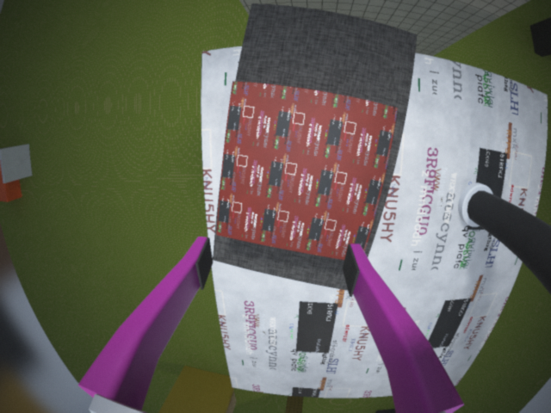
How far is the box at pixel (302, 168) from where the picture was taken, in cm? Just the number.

37.2

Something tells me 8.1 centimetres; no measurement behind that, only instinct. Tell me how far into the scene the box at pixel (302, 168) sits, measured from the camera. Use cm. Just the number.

37.2

